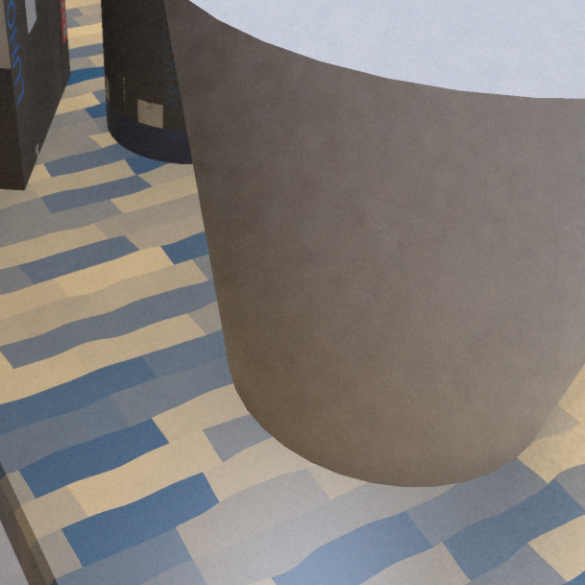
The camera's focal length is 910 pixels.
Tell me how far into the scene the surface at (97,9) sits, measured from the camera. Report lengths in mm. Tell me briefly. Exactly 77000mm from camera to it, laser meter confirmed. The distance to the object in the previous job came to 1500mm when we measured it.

It looks closer to 465mm, so I'd double-check that 77000mm.

